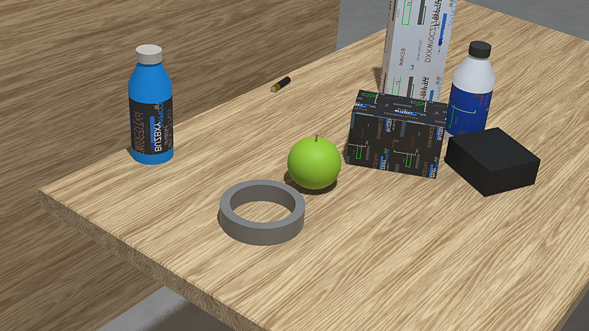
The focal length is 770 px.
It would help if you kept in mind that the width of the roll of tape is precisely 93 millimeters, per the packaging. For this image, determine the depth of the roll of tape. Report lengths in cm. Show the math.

Real size = 9.3 cm (given)
Edges: (219, 212), (304, 212)
Size in pixels = 304 − 219 = 85 px
Depth = focal length × real size ÷ size in pixels = 770 × 9.3 ÷ 85 = 84.2 cm
